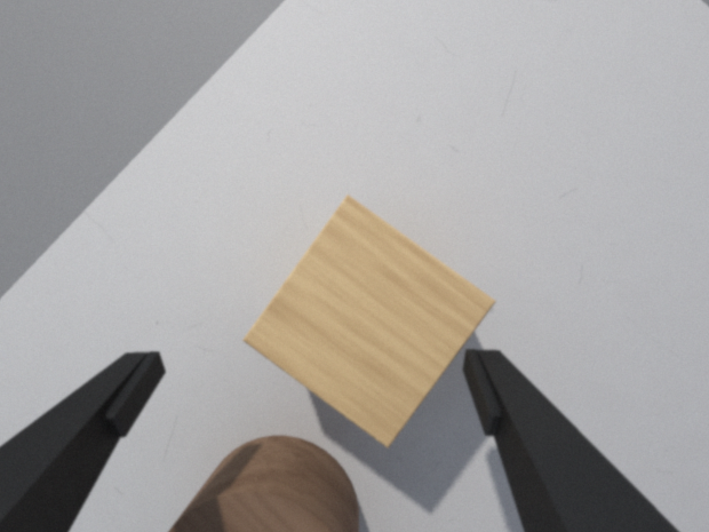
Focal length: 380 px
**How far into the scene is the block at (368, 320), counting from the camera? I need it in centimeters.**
Around 8.1 cm.

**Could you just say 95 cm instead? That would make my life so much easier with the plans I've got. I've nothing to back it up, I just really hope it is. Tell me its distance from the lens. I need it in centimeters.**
Around 8.1 cm.

